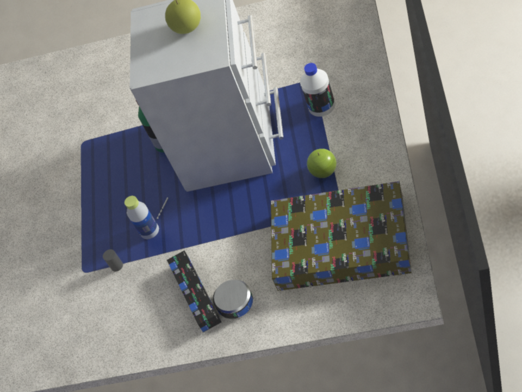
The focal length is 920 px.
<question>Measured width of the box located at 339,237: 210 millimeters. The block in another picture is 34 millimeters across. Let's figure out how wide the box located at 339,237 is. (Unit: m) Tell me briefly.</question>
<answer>Edge to edge, the box located at 339,237 spans 0.21 meters.</answer>
